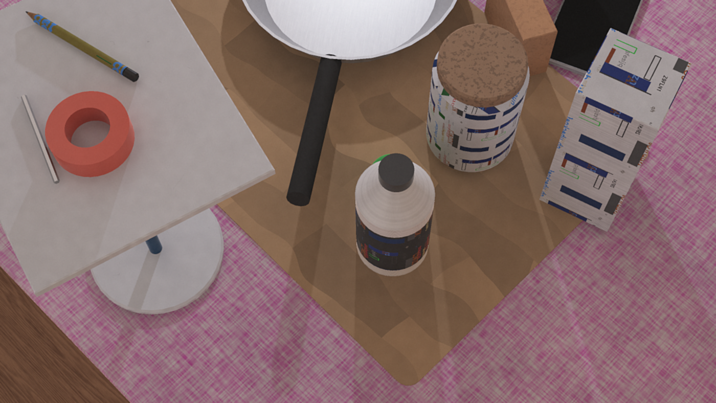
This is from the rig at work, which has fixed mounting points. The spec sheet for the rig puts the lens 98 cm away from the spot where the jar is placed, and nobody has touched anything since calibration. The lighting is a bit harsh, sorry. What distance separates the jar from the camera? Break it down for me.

Distance ~ 98.0 cm (as stated)
So the depth is 98.0 cm.
